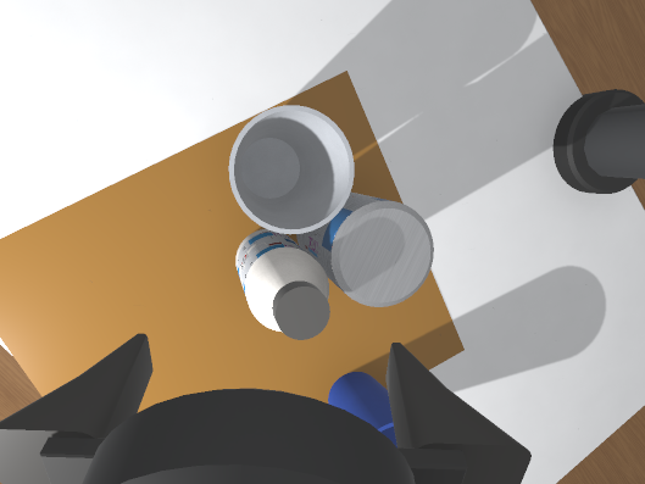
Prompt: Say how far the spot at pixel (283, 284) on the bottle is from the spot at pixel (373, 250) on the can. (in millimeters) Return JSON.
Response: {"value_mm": 59}

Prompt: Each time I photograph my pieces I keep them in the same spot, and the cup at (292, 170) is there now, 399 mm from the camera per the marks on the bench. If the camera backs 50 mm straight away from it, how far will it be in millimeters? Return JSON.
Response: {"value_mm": 449}

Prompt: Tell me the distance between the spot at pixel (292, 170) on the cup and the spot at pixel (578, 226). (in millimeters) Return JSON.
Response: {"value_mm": 278}

